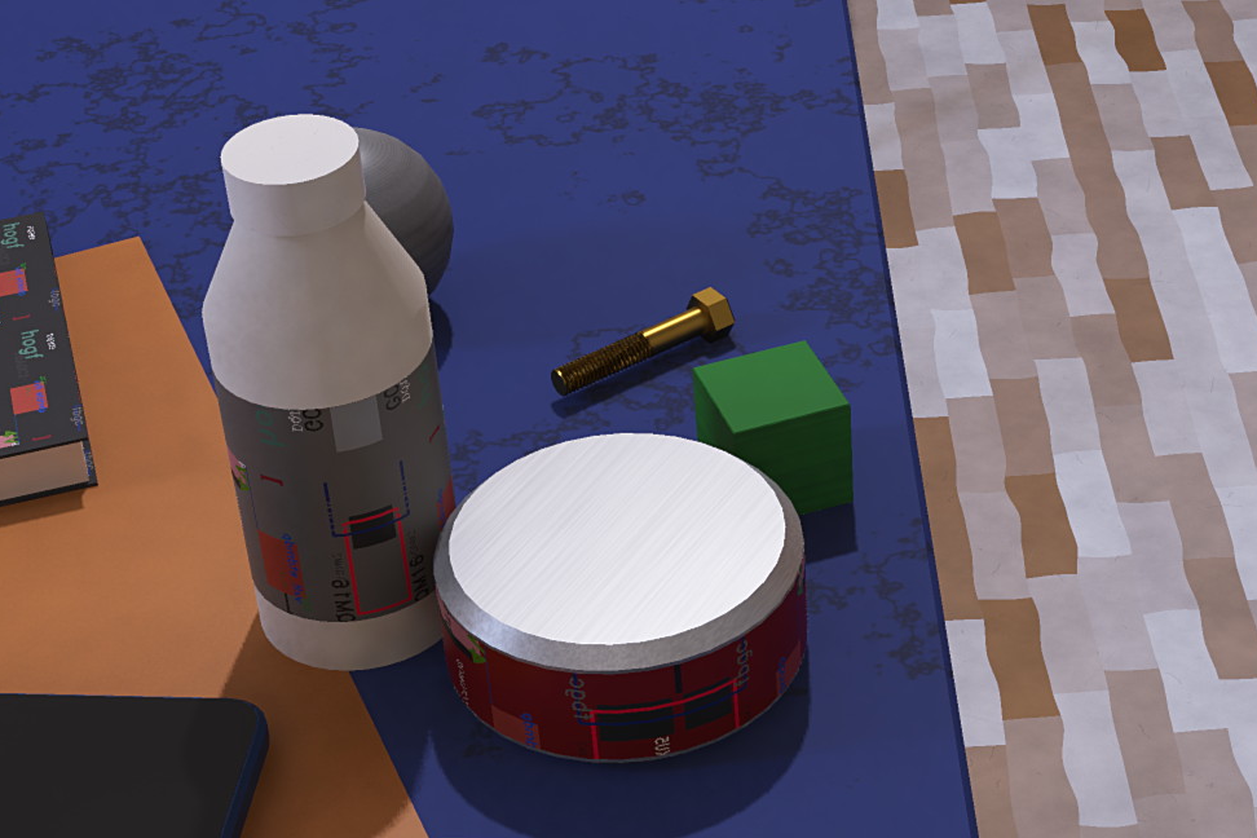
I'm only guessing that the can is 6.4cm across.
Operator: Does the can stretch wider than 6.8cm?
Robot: Yes
